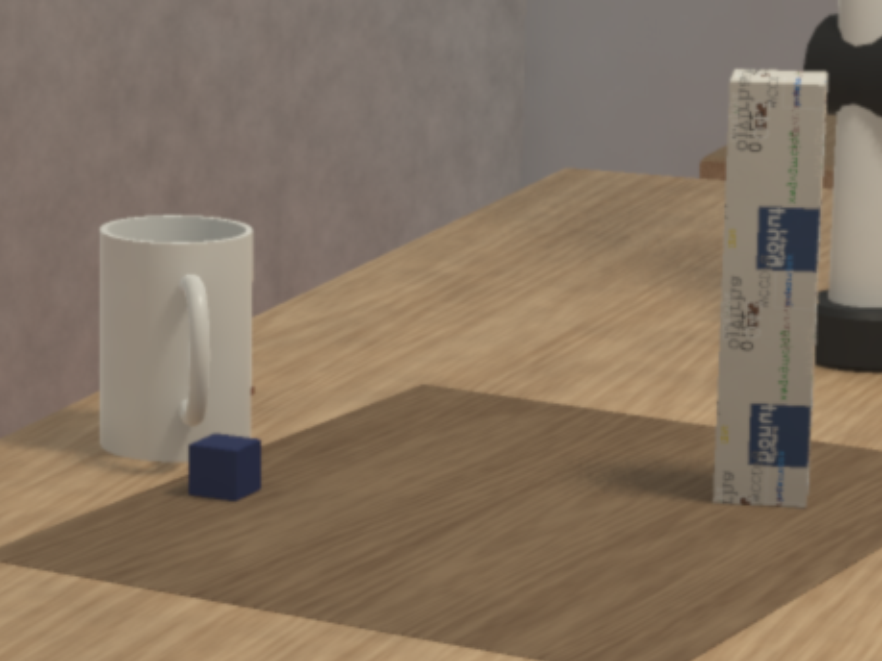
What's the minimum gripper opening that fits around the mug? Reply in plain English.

In reality, the mug is 0.07 meters wide.

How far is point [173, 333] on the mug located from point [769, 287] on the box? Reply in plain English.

The direct distance between point [173, 333] on the mug and point [769, 287] on the box works out to 0.3 meters.

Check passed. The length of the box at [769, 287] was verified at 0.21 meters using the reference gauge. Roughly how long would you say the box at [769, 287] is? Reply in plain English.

The longest visible dimension of the box at [769, 287] is 0.21 meters.

